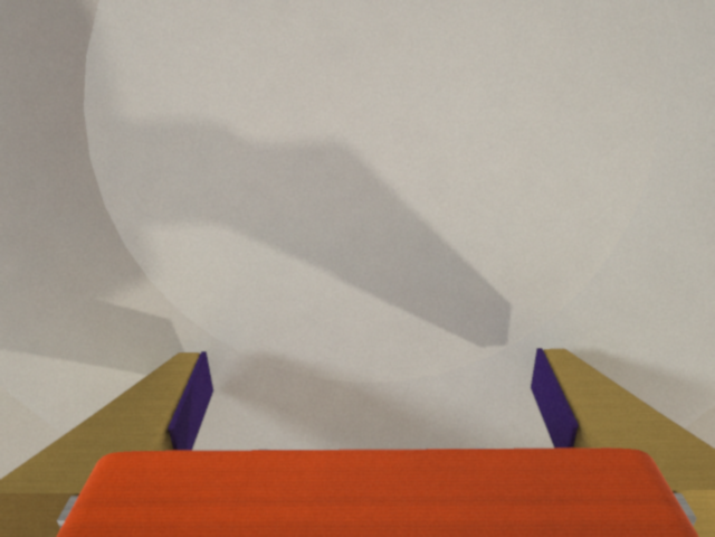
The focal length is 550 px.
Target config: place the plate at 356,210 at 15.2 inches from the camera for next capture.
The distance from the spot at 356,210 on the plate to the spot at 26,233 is 3 inches.
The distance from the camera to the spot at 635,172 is 4.9 inches.
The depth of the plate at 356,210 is 5.1 inches.
